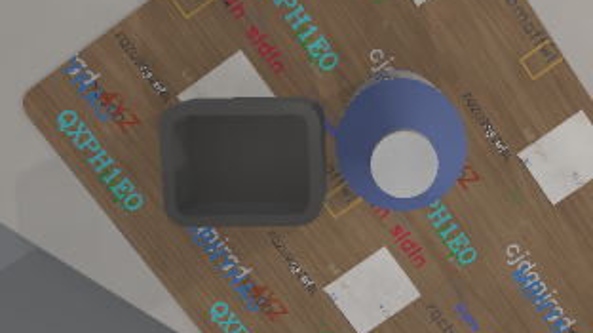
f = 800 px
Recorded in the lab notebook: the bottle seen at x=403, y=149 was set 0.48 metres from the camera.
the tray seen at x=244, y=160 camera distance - 0.77 metres
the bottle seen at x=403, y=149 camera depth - 0.48 metres
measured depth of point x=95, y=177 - 0.79 metres
